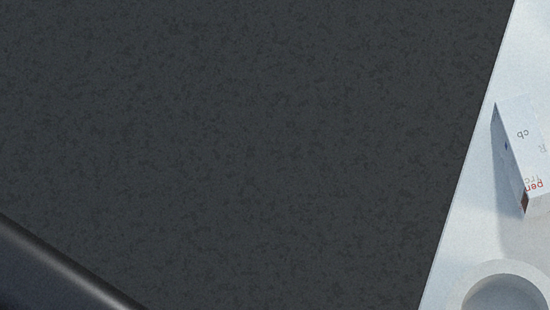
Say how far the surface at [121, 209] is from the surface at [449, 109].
approximately 0.42m

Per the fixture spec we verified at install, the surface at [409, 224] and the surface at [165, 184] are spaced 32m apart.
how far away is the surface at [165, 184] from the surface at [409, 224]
It looks closer to 0.3m, so I'd double-check that 32m.

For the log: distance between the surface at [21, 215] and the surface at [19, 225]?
approximately 1.35m

